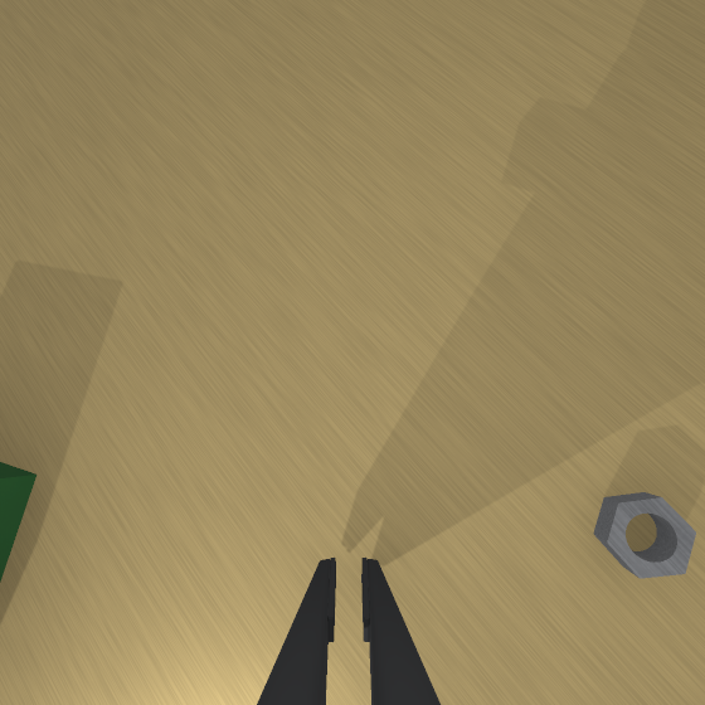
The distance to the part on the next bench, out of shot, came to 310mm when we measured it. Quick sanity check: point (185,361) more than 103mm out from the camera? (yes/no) Yes
